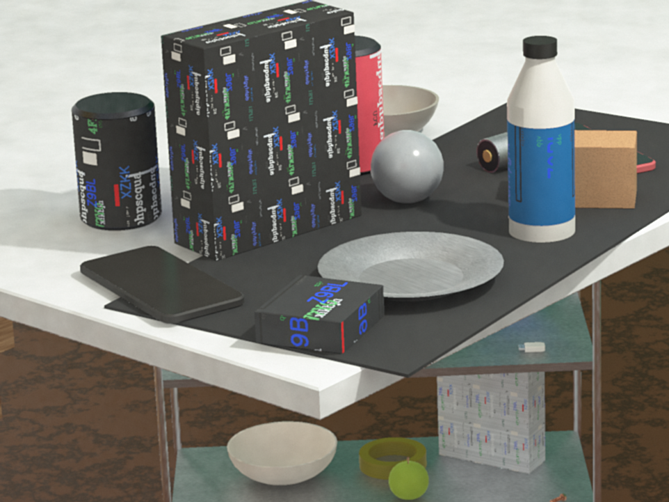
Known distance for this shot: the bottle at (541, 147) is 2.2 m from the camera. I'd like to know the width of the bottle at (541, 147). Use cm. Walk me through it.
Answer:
Depth = 220.0 cm (given)
Endpoints: (508, 139), (574, 138)
Size in pixels = sqrt((574 - 508)^2 + (139 - 138)^2) = 66 px
Focal length ≈ 2530 px
True size = depth * size in pixels / focal length = 220.0 * 66 / 2530 = 5.7 cm
